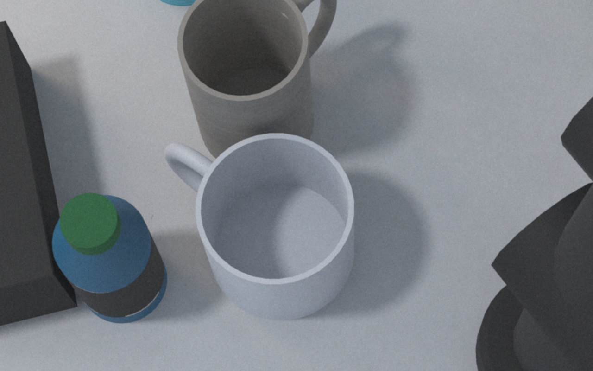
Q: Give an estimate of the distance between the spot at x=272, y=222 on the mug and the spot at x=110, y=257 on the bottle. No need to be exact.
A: As the crow flies, the spot at x=272, y=222 on the mug to the spot at x=110, y=257 on the bottle is 13 cm.
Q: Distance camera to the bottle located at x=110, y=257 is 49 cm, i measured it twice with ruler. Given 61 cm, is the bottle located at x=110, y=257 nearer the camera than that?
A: Yes
